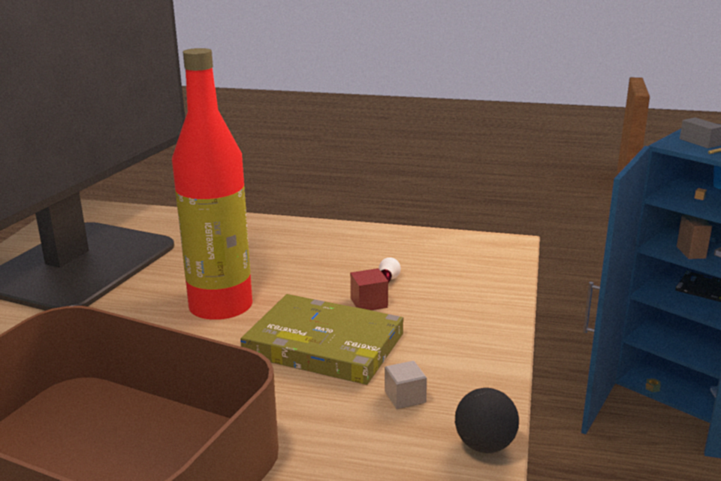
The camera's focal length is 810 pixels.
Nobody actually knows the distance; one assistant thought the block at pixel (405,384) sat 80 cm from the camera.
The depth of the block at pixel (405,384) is 77 cm.
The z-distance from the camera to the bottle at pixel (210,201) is 87.5 cm.
